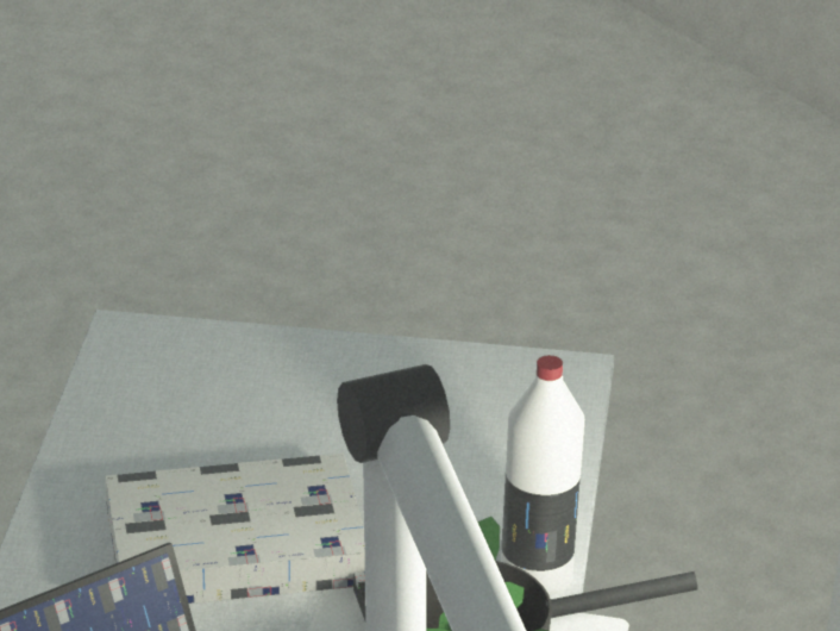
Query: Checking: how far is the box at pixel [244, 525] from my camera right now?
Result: 10.9 ft.
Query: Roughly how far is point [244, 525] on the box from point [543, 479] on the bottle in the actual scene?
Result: 1.2 ft.
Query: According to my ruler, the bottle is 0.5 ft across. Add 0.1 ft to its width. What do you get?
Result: 0.6 ft.
